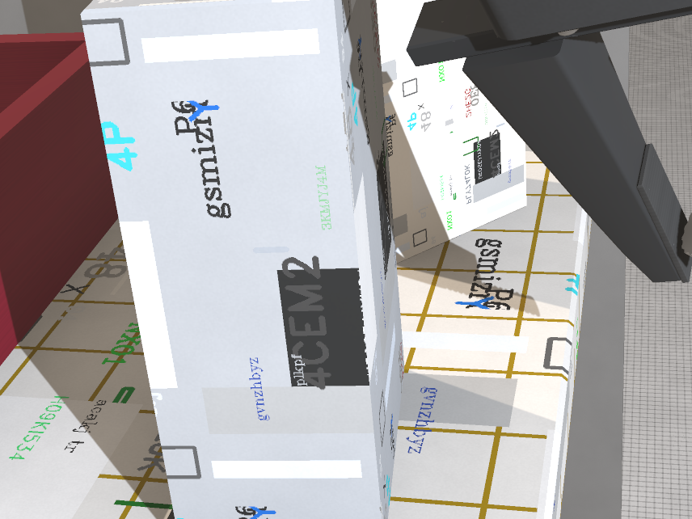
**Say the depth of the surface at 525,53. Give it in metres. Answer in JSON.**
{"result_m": 0.259}

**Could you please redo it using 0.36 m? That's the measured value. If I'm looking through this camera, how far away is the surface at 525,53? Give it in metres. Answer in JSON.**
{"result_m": 0.36}

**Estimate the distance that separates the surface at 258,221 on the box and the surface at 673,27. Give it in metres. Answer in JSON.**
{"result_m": 4.209}

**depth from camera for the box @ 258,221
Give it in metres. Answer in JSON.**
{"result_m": 0.419}

